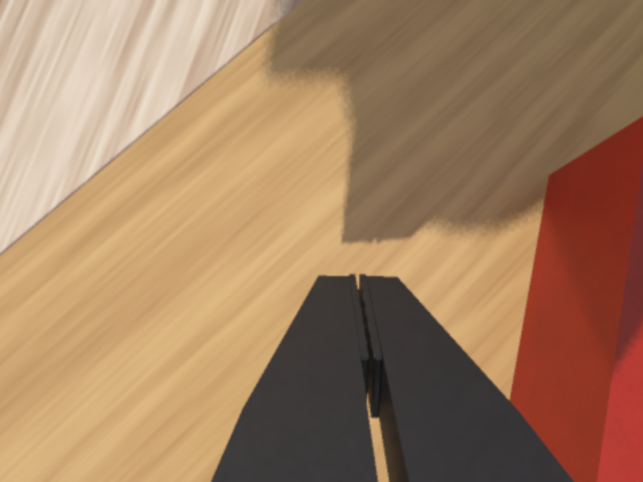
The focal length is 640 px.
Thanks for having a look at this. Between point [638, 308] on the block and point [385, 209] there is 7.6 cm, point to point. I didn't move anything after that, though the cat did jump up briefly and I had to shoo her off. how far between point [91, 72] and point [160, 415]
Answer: Around 10.4 cm
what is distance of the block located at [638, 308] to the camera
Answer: Around 14.2 cm
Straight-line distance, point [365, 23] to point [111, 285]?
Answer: Around 11.2 cm
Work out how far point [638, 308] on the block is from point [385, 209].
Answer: 7.6 cm
